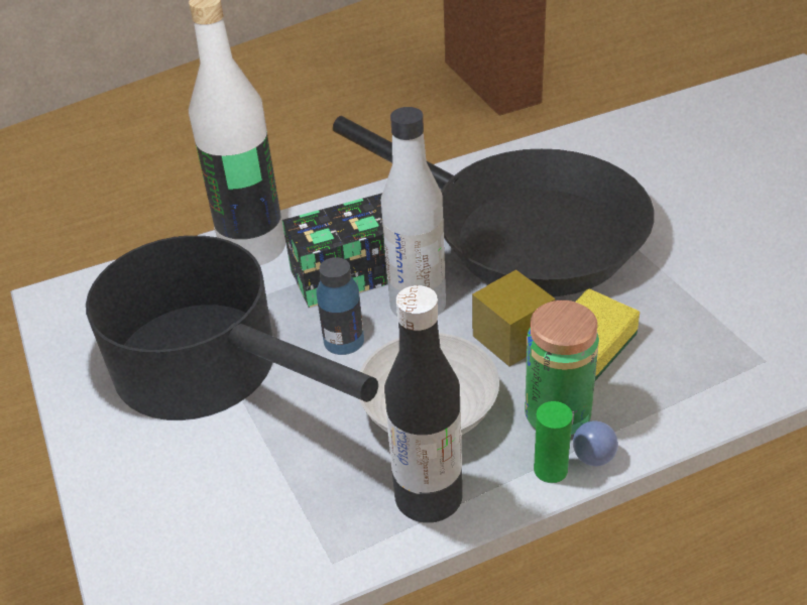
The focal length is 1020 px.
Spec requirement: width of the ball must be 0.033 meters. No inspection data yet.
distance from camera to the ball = 0.883 meters
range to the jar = 0.866 meters
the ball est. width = 0.038 meters
